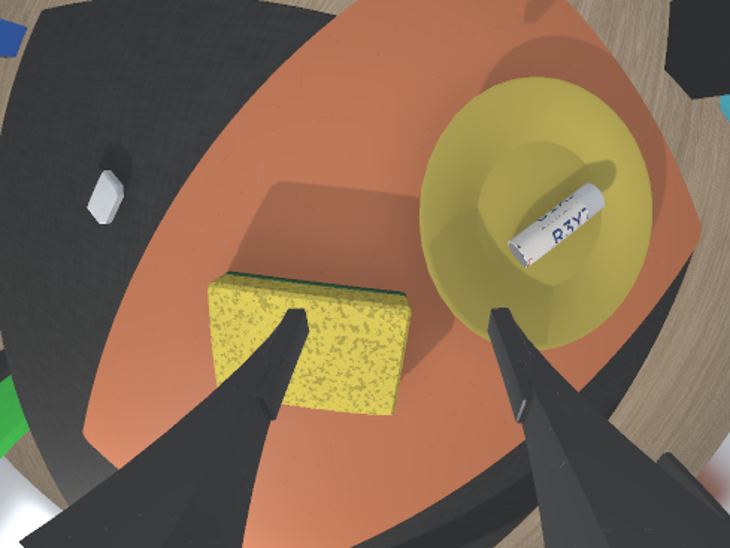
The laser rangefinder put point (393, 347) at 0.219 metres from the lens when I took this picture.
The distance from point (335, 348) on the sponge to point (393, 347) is 0.041 metres.
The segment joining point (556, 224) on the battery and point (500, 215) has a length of 0.043 metres.
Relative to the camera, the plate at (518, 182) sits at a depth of 0.215 metres.
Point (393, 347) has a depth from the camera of 0.219 metres.
